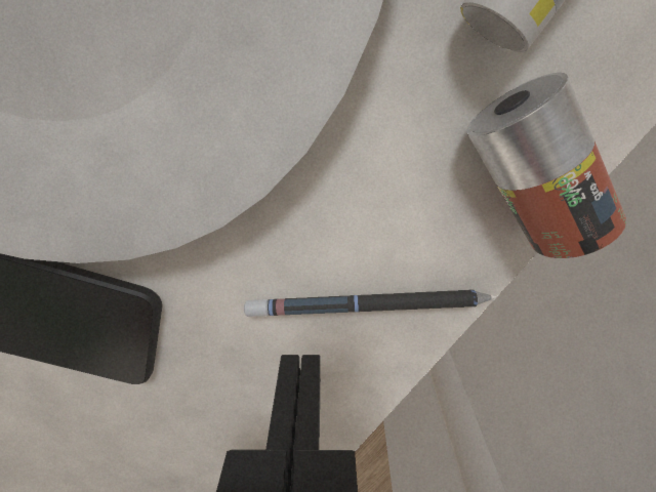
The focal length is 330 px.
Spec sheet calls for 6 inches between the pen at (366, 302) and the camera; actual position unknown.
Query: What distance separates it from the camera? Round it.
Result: 7 inches
